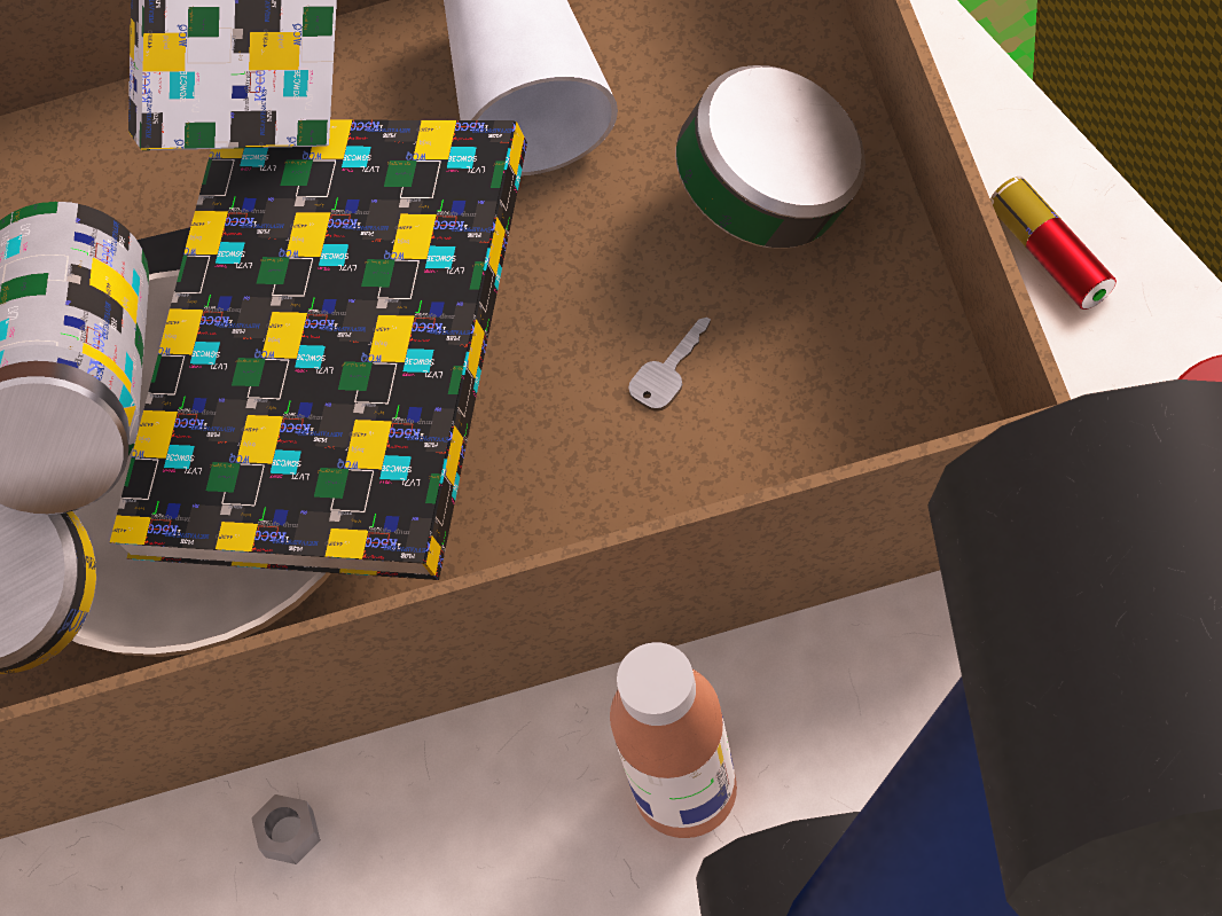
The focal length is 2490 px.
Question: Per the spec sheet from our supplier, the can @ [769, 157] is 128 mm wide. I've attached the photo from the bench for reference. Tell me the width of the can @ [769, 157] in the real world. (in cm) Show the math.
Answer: Actual size = 12.8 cm (from the question)
No estimate is needed, so the answer is 12.8 cm.
